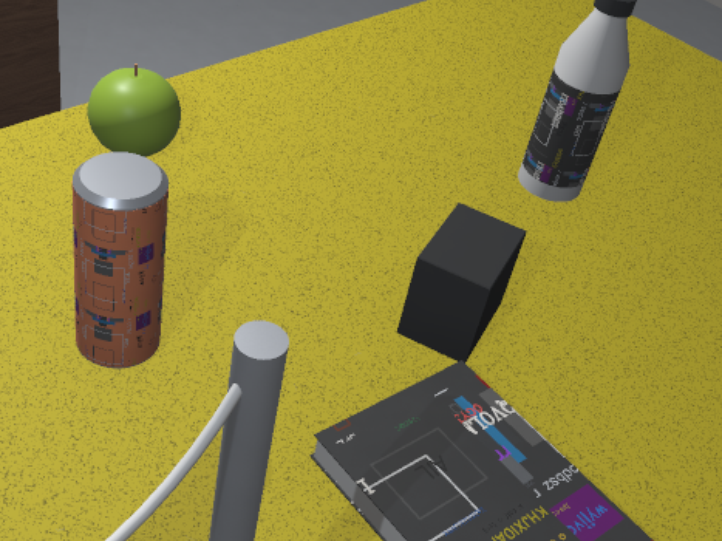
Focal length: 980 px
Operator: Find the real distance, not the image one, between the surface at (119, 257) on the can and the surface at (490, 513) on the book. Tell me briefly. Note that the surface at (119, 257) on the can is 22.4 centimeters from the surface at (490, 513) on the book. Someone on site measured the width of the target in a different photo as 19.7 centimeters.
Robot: I'll go with the given 22.4 centimeters.
